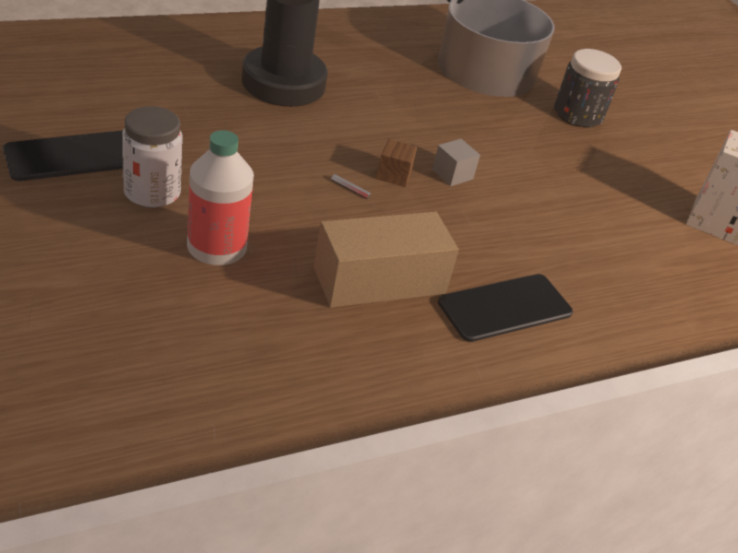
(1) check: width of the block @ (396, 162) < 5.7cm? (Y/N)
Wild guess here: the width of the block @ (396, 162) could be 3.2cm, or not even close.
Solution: Y
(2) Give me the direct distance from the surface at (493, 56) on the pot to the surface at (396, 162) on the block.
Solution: About 31.1cm, straight-line.
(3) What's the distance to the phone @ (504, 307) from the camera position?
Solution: About 106.6cm.
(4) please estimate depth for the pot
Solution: Around 139.9cm.
